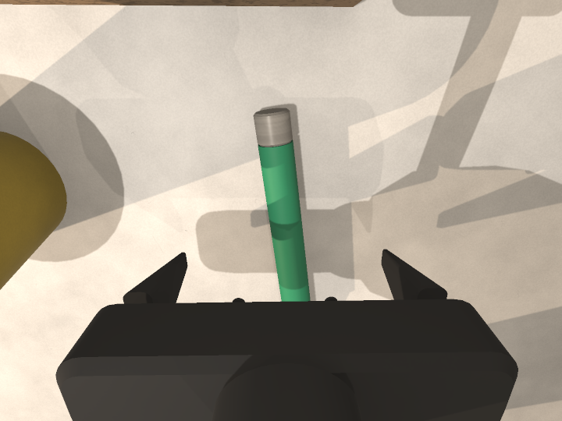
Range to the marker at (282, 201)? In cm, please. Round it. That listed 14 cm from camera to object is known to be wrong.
17
